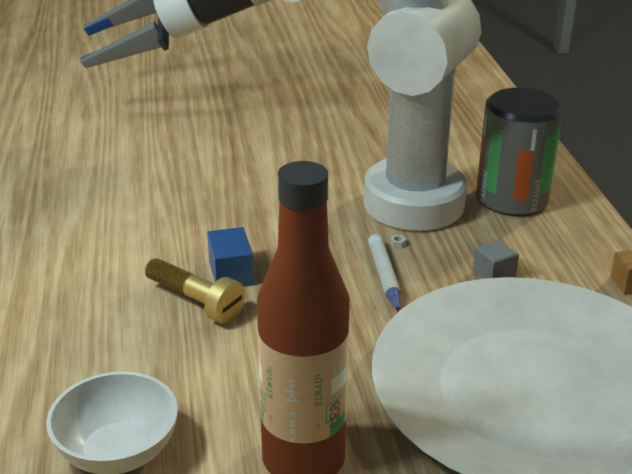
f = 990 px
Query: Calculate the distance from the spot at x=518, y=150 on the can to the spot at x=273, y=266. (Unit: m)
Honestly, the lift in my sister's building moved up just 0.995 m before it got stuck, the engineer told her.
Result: About 0.409 m
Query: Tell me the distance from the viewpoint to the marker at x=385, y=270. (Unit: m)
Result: About 0.887 m
